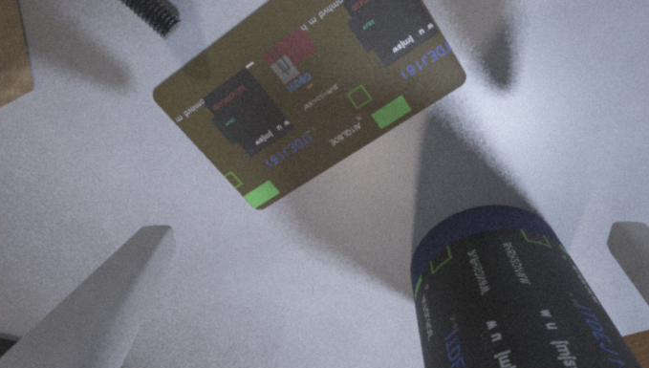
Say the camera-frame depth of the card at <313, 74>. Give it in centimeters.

15 cm

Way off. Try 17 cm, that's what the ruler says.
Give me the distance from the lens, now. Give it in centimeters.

17 cm

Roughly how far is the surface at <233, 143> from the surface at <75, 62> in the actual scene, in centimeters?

6 cm

